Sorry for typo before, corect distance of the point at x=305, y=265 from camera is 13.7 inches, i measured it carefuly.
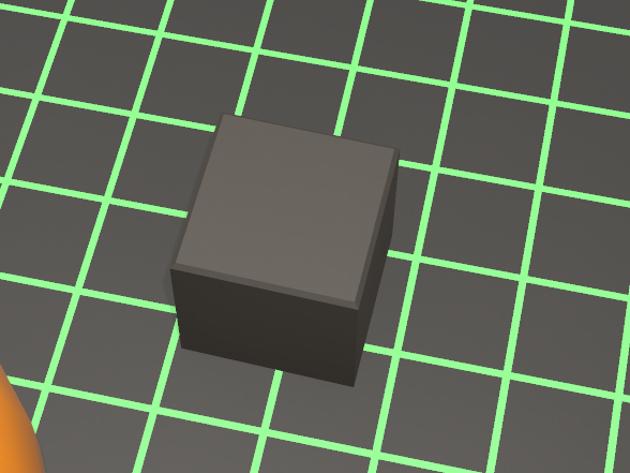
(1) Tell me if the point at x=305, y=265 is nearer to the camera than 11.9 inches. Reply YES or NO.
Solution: NO
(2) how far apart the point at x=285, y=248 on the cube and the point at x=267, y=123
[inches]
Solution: 1.2 inches
